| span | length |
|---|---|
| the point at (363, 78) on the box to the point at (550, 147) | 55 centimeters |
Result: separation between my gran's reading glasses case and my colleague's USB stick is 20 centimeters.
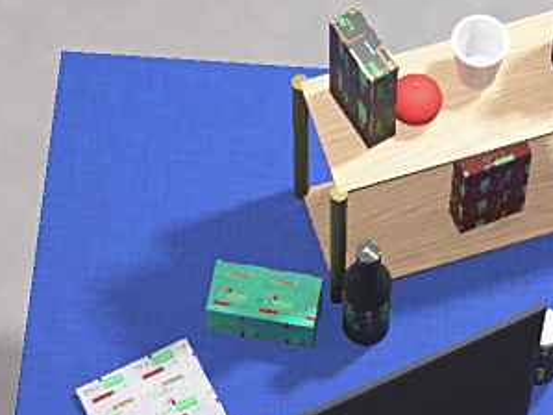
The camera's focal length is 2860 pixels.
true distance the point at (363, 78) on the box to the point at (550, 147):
55 centimeters.
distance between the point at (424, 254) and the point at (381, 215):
8 centimeters.
